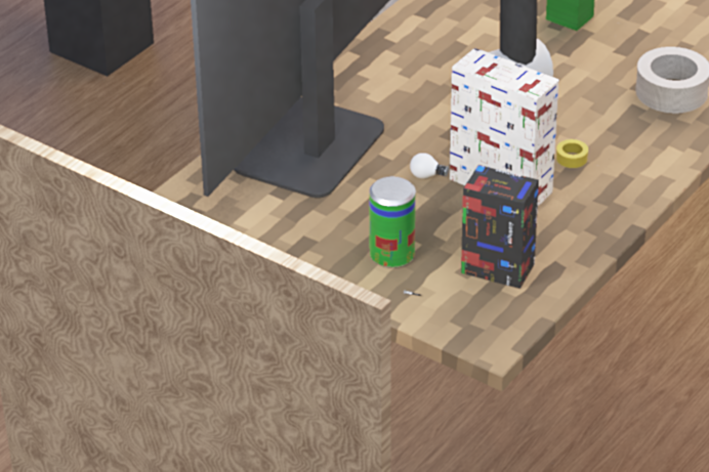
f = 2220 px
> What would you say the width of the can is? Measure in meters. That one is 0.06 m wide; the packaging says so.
0.06 m
